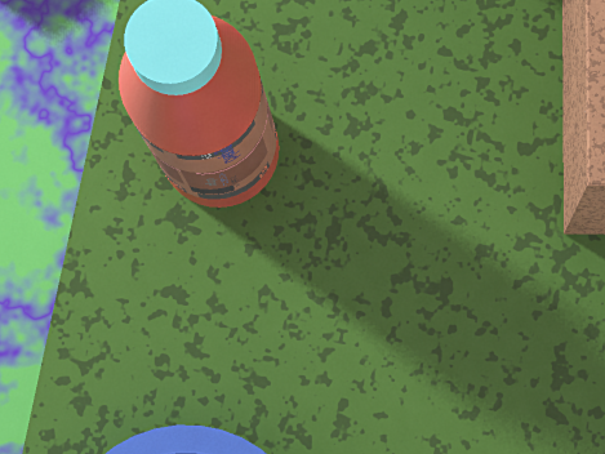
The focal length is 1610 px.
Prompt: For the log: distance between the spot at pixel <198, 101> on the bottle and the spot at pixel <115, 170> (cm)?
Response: 12.9cm.

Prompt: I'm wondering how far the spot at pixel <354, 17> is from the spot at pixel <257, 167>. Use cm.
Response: 8.7cm.

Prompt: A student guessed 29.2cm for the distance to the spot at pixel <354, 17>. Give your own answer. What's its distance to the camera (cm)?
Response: 67.2cm.

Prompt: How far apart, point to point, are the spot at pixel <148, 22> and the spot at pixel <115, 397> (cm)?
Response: 18cm.

